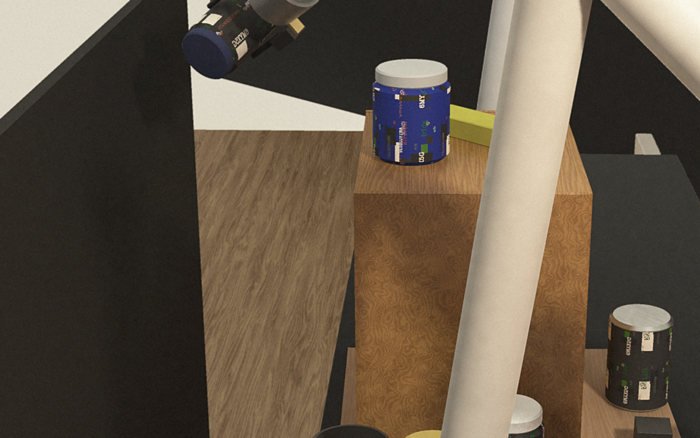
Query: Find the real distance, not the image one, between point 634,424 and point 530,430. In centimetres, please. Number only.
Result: 21.4
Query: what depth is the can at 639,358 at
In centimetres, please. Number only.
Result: 163.4
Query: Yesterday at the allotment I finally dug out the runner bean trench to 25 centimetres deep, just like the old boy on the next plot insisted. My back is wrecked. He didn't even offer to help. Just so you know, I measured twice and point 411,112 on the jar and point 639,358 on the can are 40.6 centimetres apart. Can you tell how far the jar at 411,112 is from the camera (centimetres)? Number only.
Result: 150.2
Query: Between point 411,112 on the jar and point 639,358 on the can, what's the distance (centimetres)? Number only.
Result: 40.6
